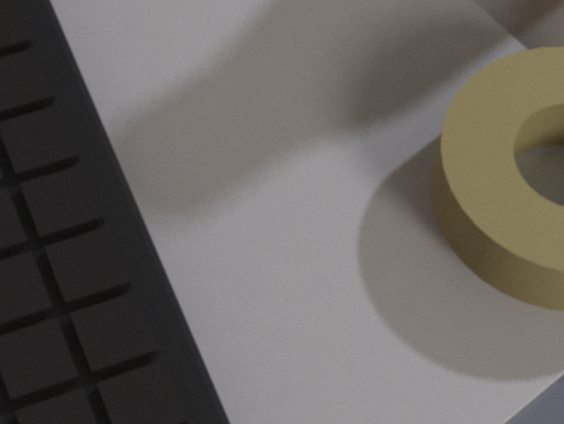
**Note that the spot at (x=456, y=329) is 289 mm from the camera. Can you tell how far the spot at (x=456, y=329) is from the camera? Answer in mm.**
289

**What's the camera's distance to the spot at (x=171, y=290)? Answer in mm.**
279

